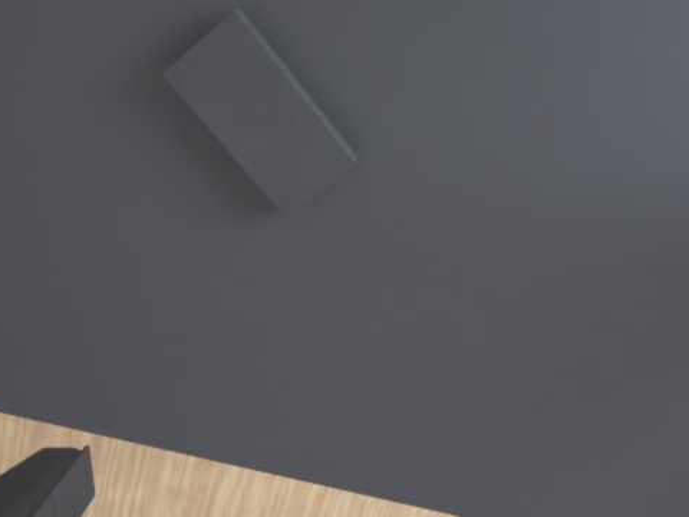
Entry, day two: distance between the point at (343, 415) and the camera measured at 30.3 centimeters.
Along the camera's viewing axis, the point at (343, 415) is 30.3 centimeters out.
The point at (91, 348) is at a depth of 29.4 centimeters.
